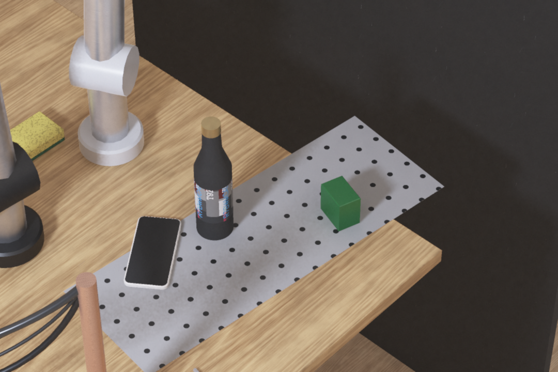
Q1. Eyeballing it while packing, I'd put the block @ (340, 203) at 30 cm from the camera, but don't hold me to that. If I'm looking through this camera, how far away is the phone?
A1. 293 cm.

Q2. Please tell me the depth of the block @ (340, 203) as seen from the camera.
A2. 292 cm.

